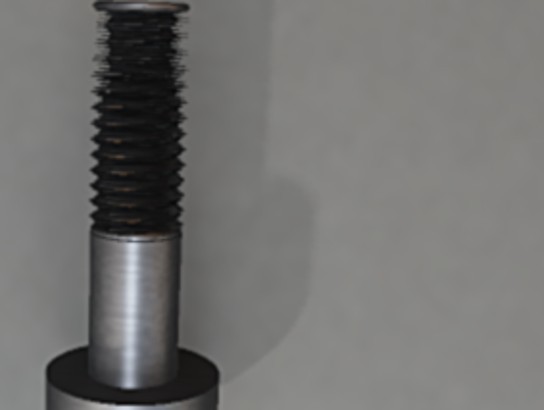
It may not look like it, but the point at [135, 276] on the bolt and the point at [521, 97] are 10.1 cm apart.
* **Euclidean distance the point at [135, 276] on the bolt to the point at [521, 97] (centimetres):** 10.1
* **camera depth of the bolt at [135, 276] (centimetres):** 20.1
